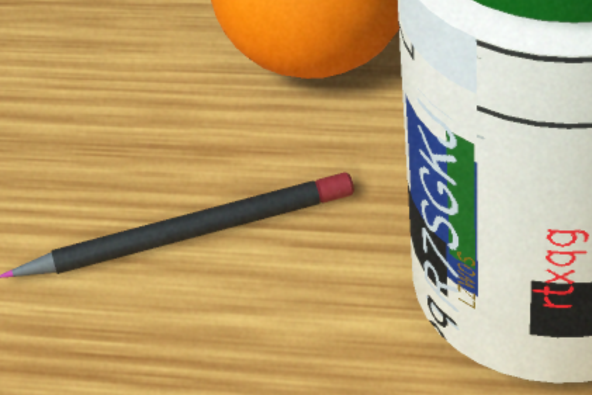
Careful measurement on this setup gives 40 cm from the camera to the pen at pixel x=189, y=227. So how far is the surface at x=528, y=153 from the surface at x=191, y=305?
11.1 cm
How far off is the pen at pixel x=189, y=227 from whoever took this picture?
40 cm
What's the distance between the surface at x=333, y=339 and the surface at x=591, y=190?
8.7 cm
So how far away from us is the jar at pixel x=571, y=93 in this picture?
29.5 cm
